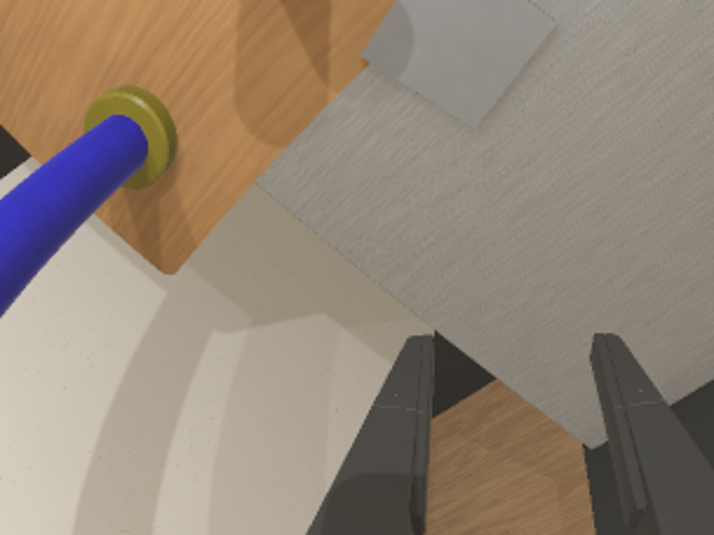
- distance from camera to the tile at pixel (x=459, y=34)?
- about 36.6 centimetres
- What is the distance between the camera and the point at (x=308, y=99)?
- about 42.5 centimetres
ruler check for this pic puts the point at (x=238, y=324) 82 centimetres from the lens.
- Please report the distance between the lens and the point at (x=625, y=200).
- about 41.8 centimetres
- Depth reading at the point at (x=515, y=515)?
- about 125.6 centimetres
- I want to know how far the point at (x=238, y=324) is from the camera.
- 82 centimetres
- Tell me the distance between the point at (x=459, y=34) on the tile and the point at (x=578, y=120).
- about 11.2 centimetres
